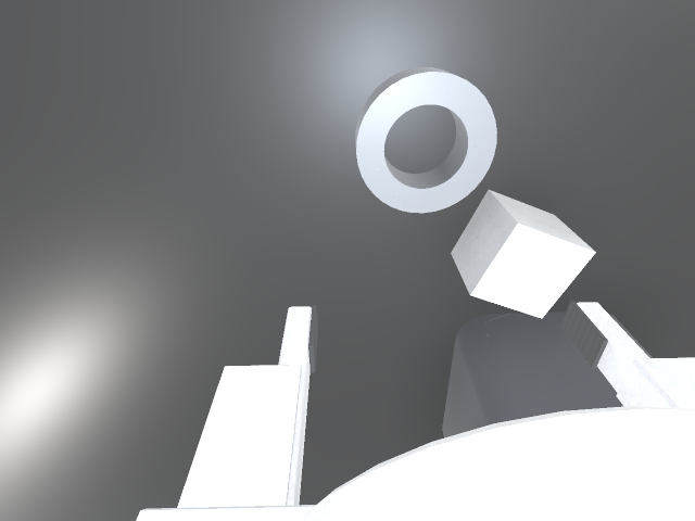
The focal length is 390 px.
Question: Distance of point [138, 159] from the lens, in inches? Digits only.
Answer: 6.6

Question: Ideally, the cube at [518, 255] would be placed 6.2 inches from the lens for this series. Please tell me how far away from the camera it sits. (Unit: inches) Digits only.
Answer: 6

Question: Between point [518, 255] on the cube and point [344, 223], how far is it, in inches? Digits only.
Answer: 3.1

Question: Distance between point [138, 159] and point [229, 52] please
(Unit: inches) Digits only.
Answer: 2.4

